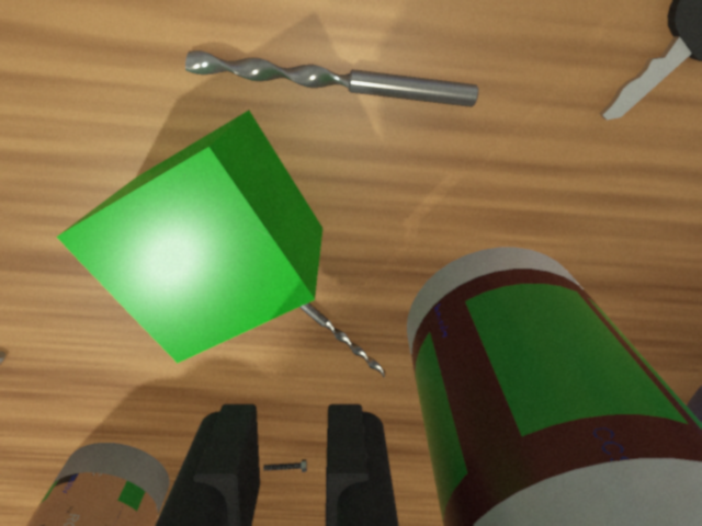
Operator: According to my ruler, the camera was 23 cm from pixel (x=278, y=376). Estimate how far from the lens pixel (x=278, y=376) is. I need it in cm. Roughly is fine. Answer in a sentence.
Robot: That's 23 cm.
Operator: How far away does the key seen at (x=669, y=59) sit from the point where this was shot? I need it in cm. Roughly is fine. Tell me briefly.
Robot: 16 cm.
